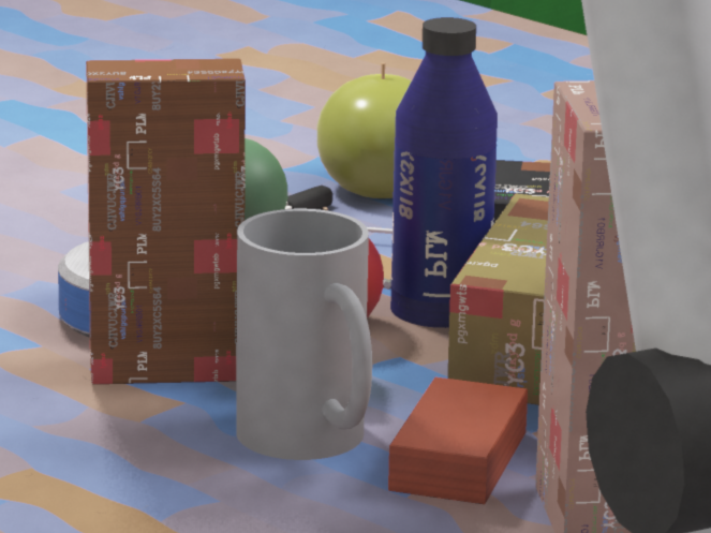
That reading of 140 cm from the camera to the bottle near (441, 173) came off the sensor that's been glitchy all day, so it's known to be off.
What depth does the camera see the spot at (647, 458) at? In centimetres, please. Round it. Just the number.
115
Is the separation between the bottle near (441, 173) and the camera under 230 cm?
Yes
